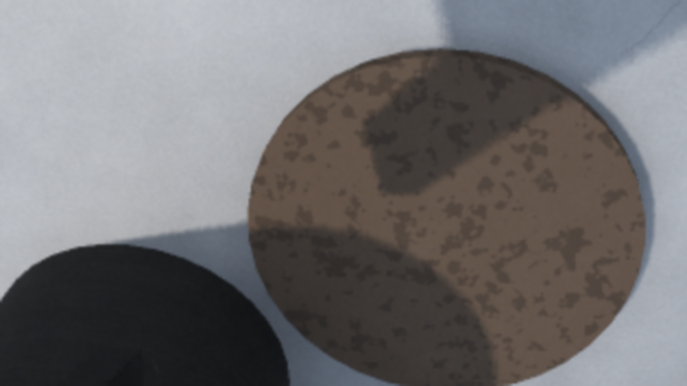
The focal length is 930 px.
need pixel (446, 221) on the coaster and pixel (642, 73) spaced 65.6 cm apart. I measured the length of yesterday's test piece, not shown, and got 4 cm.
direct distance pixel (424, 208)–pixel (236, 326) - 5.2 cm
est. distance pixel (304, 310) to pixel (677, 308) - 8.7 cm
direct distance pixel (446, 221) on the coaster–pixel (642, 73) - 5.2 cm
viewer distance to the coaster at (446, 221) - 20 cm
